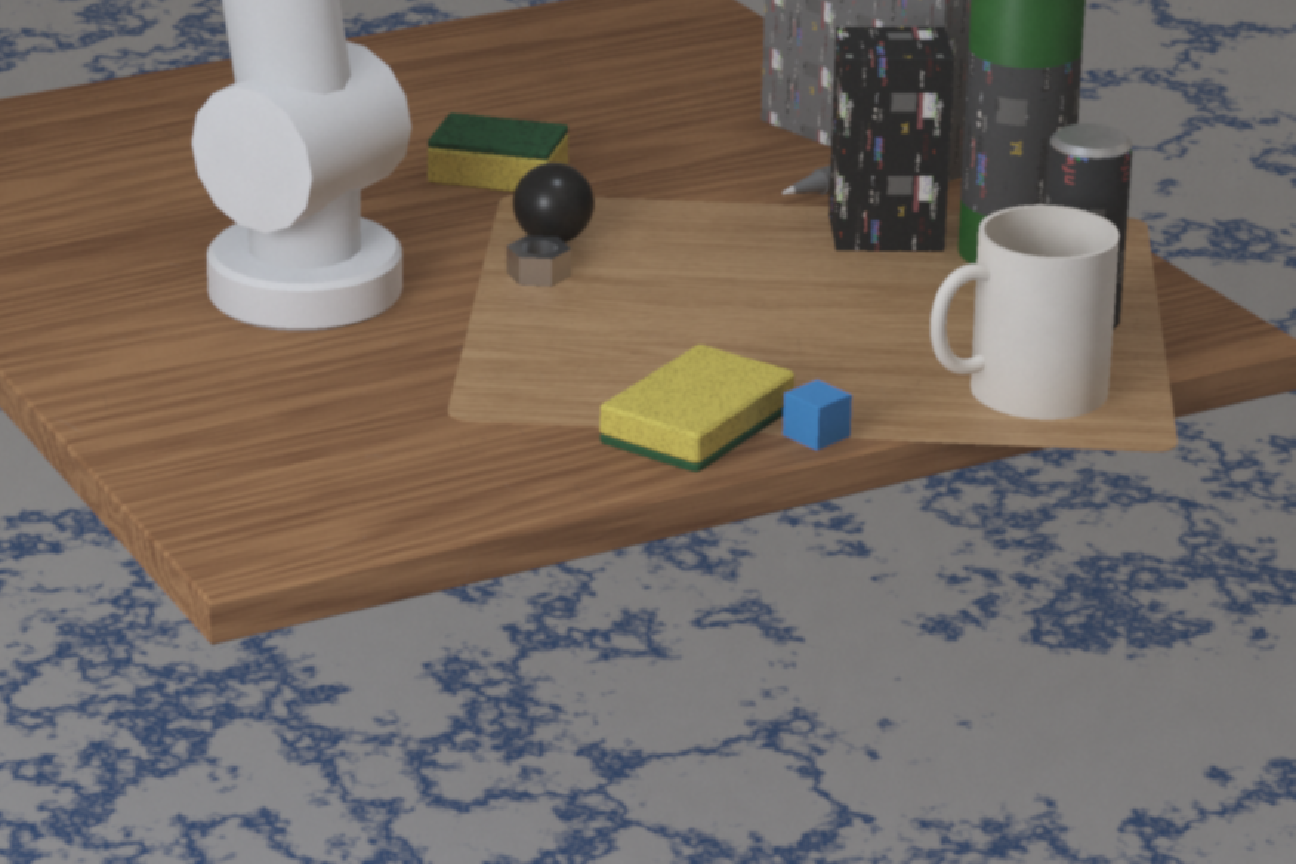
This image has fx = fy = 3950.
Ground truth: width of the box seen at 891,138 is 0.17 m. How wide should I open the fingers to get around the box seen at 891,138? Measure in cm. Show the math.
Physical size ≈ 17.0 cm, as given
Answer: 17.0 cm
